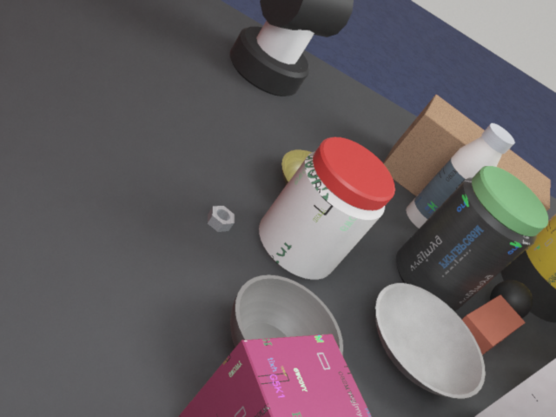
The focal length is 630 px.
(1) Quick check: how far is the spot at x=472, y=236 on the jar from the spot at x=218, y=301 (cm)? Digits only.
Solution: 22.7
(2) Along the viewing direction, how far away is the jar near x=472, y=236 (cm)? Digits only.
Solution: 53.7
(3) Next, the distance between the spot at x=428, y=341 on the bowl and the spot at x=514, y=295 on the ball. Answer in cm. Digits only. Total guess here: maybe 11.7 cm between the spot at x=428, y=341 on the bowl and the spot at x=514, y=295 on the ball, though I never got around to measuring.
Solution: 12.6
